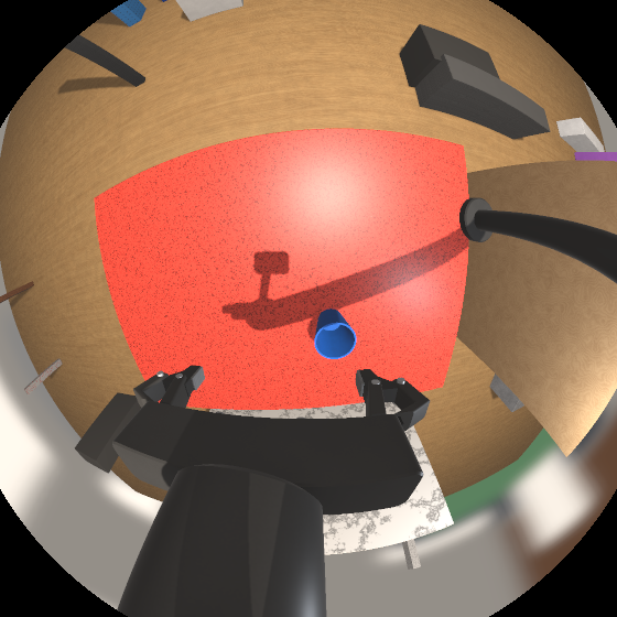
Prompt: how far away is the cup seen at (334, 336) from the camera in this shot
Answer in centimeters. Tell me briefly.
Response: Somewhere near 39.5 centimetres.

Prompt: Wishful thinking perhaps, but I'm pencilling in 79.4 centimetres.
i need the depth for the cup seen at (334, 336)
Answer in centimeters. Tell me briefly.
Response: I'd say 39.5 centimetres.

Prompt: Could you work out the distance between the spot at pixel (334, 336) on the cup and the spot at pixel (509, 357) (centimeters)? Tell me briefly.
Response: The distance is about 52.5 centimetres.

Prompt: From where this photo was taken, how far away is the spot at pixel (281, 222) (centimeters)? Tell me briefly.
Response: The spot at pixel (281, 222) sits about 34.2 centimetres away.

